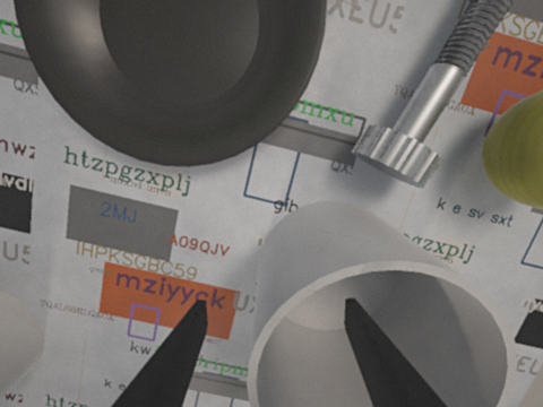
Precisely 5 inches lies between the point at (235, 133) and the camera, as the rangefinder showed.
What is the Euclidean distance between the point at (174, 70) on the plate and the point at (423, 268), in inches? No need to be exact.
5 inches
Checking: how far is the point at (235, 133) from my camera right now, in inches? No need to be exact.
5 inches from the camera.
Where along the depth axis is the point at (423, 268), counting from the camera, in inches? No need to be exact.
The camera is 3 inches from the point at (423, 268).
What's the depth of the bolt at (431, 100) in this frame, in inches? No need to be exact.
4 inches from the camera.
